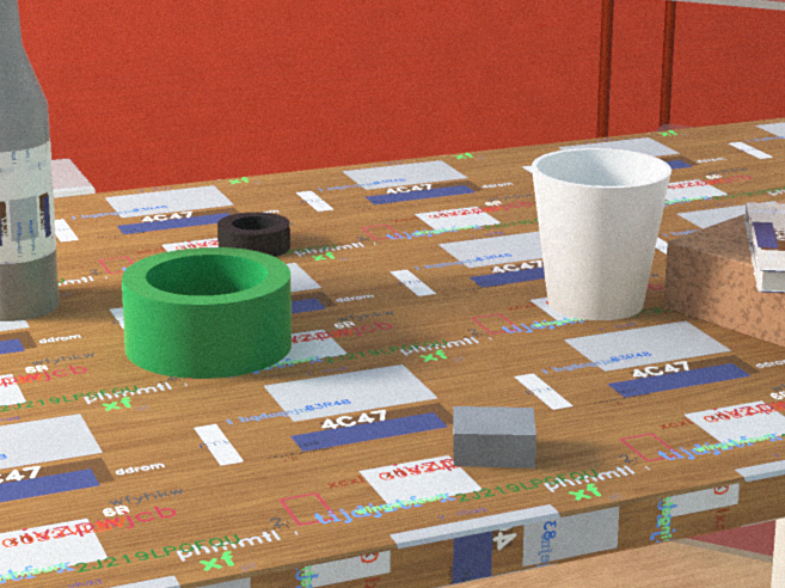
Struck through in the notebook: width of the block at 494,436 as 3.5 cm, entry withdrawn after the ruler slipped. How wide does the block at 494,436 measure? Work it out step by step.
Depth: about 97.8 cm
Opposite edges: (453, 436), (535, 437)
Size in the image = sqrt((535 - 453)^2 + (437 - 436)^2) = 82 px
Focal length: about 1810 px
Real size = depth * size in the image / focal length = 97.8 * 82 / 1810 = 4.4 cm
